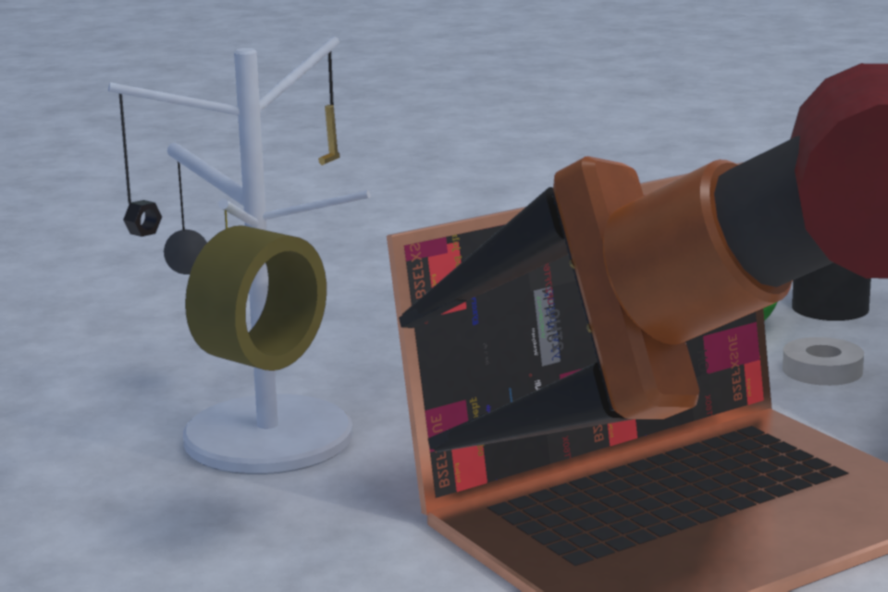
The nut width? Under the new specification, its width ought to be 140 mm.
That'd be about 29 mm.
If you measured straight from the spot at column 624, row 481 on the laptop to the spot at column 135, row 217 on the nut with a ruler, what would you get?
About 431 mm.
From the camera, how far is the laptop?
The laptop sits about 1331 mm away.
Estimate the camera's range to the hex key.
1439 mm.
